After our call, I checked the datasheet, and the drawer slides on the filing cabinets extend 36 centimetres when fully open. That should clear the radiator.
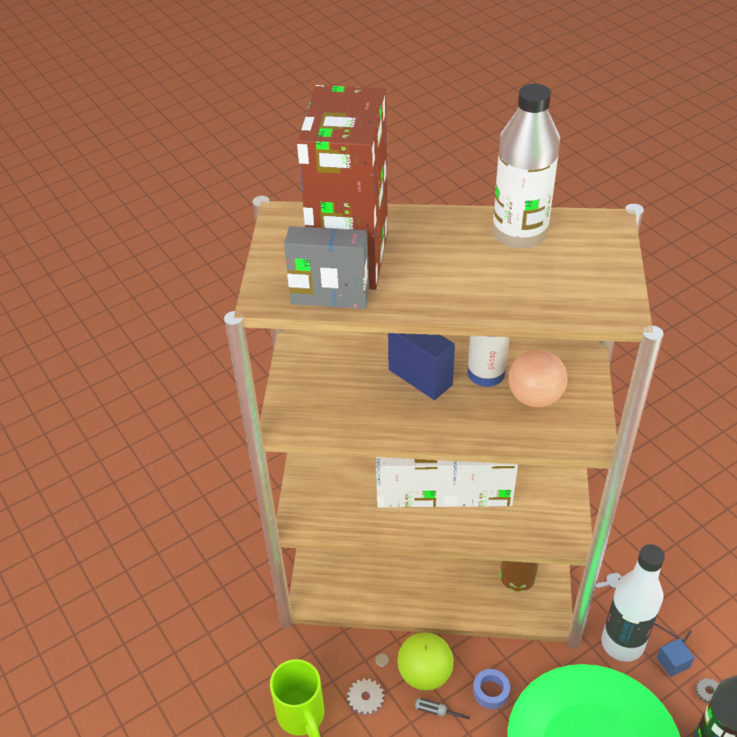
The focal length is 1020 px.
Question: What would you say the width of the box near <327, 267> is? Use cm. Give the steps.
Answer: Depth: about 99.0 cm
Edge pixels: (286, 265), (368, 269)
Span in pixels = sqrt((368 - 286)^2 + (269 - 265)^2) = 82 px
True span = depth * span in pixels / focal length = 99.0 * 82 / 1020 = 8.0 cm
